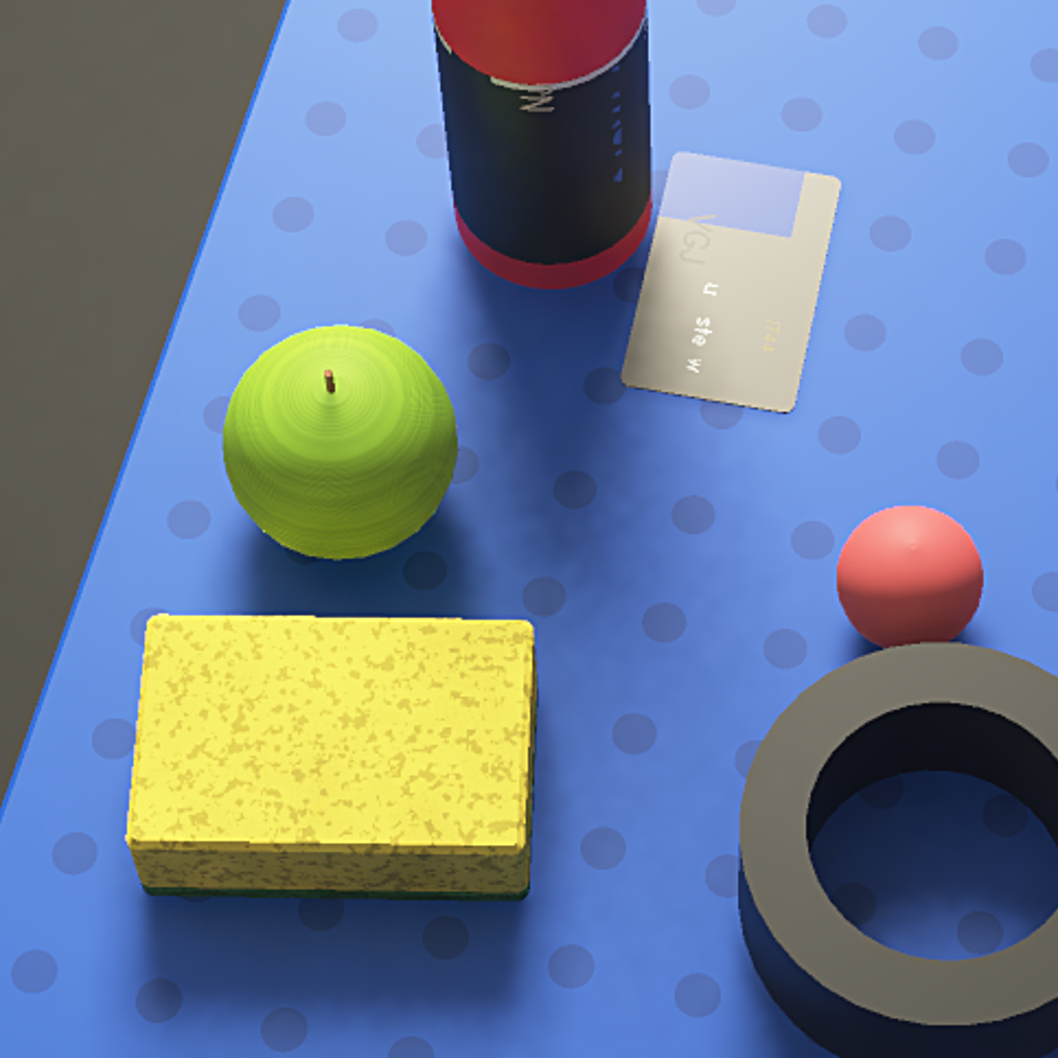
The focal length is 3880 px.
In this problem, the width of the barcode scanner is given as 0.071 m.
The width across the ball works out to 0.042 m.
